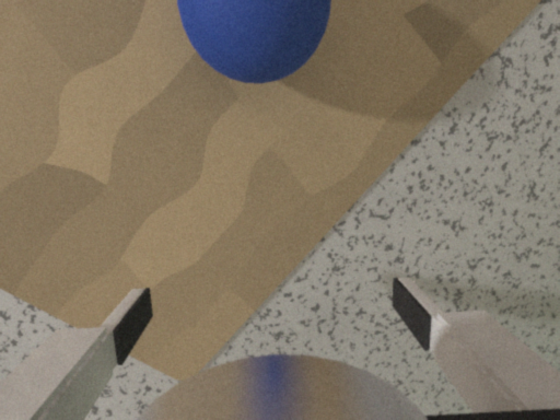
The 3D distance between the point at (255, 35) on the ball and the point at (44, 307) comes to 20 cm.
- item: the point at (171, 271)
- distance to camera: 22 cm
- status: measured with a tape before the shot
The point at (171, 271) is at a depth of 22 cm.
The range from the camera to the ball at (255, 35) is 13 cm.
